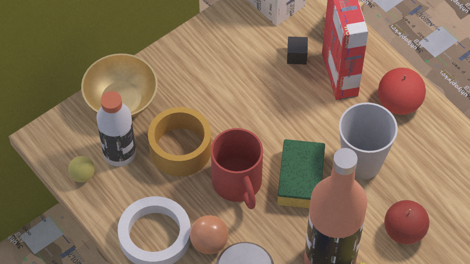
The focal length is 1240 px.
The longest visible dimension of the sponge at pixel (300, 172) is 0.1 metres.
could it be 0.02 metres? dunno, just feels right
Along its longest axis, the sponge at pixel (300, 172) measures 0.1 metres.
